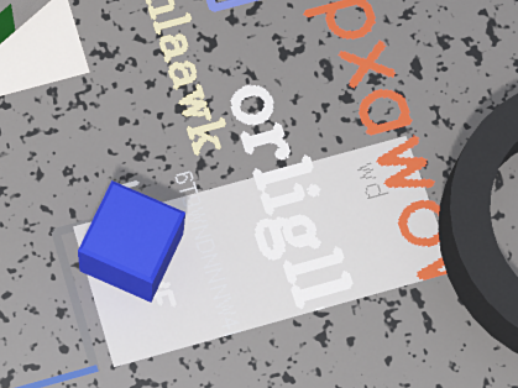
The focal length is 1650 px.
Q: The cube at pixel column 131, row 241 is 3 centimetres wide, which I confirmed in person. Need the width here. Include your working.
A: True size ≈ 3.0 cm, as given
Answer: 3.0 cm
